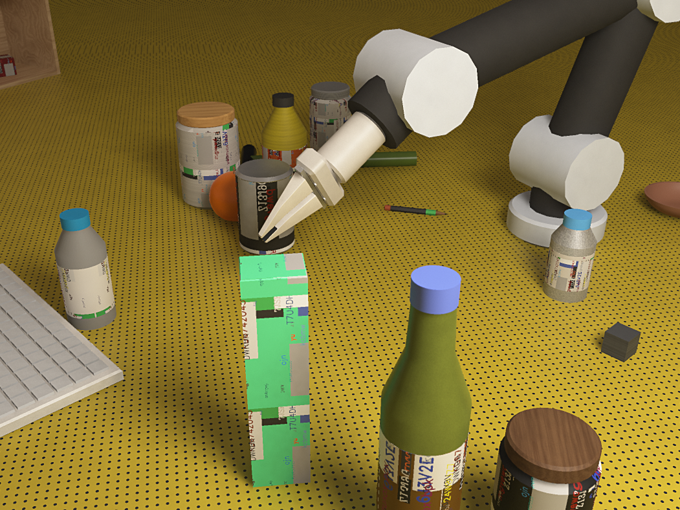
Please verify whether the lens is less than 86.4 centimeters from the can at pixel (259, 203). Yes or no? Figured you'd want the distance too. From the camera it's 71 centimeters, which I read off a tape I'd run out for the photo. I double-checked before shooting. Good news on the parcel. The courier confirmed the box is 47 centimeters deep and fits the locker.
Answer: yes
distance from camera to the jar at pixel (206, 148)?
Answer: 79.9 centimeters
